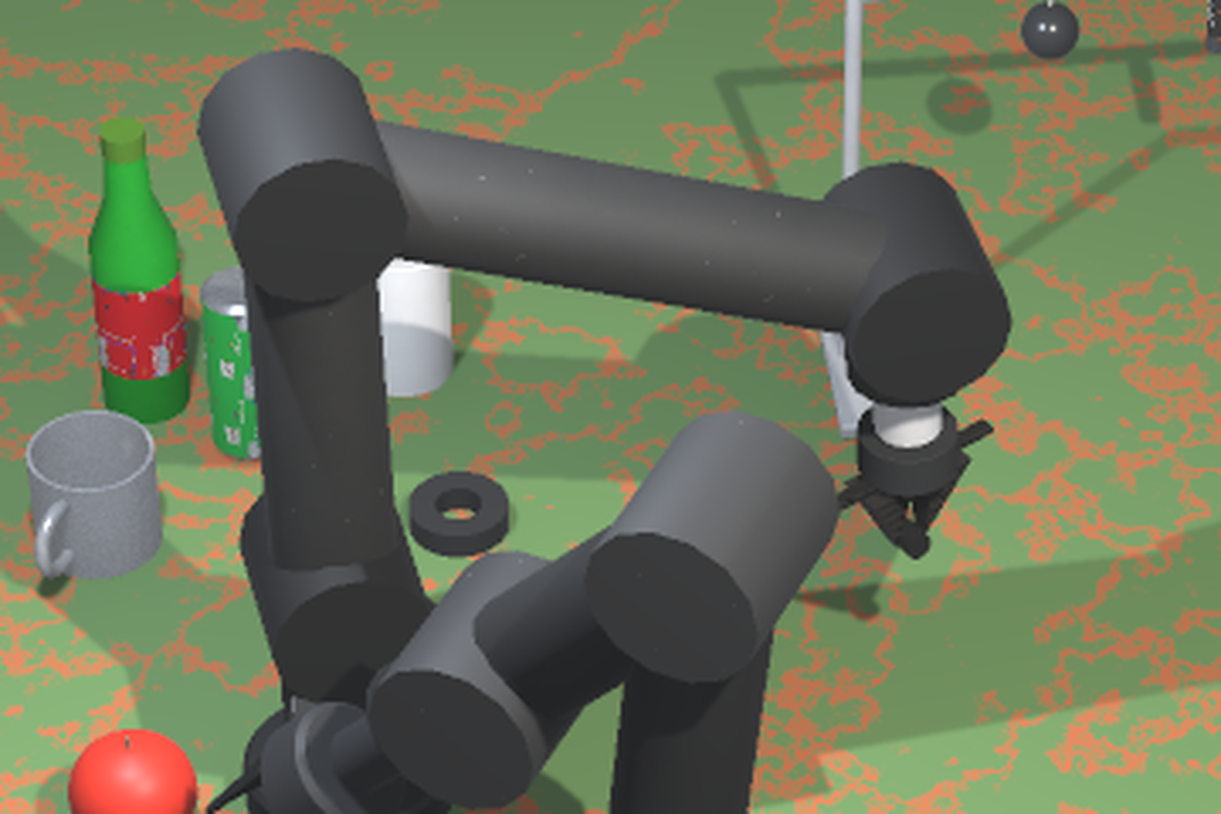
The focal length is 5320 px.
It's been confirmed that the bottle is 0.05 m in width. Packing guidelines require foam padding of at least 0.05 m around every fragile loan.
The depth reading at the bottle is 3.18 m.
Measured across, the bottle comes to 0.05 m.
